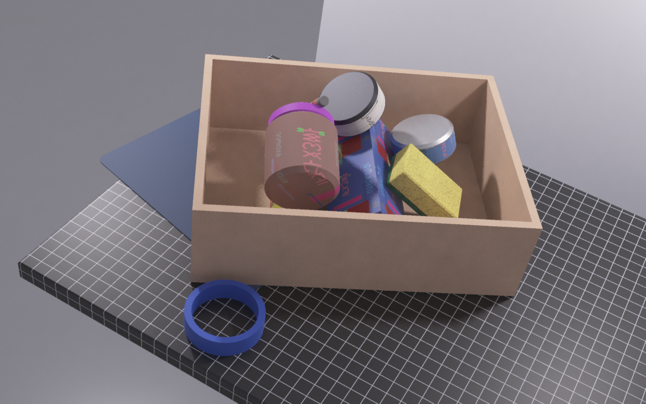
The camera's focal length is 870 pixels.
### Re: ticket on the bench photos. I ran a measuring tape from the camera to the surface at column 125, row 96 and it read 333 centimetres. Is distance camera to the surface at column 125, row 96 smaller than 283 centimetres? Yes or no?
No.

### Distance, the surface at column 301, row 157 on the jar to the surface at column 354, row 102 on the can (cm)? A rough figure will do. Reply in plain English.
The Euclidean distance from the surface at column 301, row 157 on the jar to the surface at column 354, row 102 on the can measures 19 centimetres.

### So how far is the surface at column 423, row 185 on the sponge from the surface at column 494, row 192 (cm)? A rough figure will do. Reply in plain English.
Measured point to point, the surface at column 423, row 185 on the sponge and the surface at column 494, row 192 are 18 centimetres apart.

